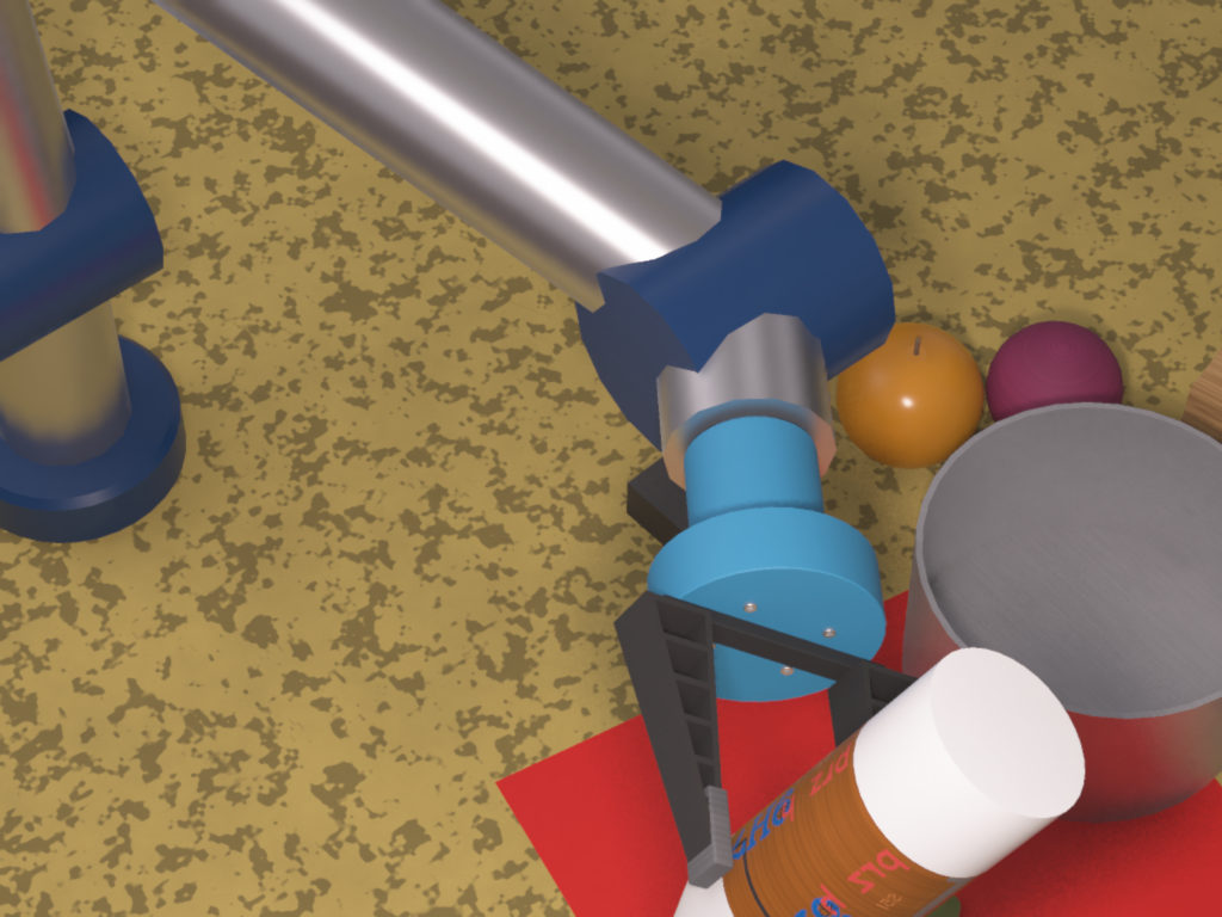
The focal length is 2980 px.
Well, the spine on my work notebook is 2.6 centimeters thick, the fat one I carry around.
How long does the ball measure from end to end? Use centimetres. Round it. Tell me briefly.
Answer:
The longest visible dimension of the ball is 6 centimeters.
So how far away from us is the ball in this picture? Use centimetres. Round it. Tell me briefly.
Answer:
Relative to the camera, the ball sits at a depth of 143 centimeters.
